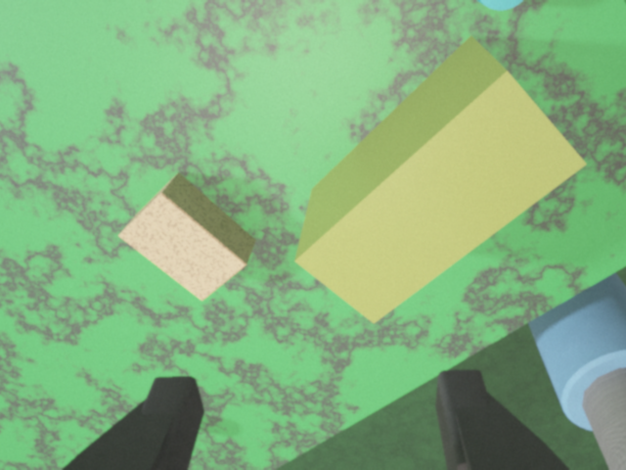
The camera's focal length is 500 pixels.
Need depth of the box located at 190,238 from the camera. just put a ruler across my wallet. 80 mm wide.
Approximately 309 mm
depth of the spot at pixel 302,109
Approximately 292 mm
